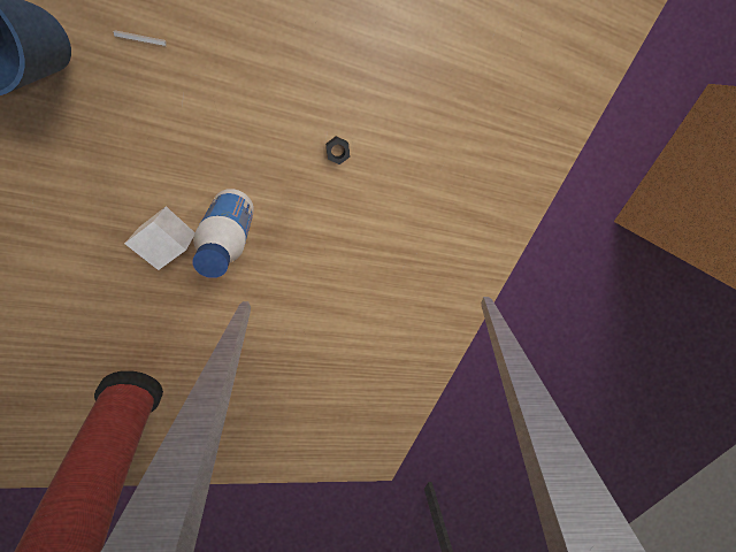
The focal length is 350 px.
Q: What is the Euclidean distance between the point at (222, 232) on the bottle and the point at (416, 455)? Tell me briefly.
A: It comes to 249.5 cm.
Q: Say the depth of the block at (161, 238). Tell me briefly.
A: It's roughly 38.9 cm from the lens.
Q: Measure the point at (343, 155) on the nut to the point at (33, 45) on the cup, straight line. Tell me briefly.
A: Roughly 26.8 cm in a straight line.
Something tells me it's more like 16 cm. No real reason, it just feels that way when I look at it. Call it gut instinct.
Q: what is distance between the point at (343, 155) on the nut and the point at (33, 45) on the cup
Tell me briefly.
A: 26.8 cm or so.
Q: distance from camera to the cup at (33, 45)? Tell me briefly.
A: About 26.5 cm from the camera.
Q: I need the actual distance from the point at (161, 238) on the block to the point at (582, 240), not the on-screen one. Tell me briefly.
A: That's roughly 173.8 cm.
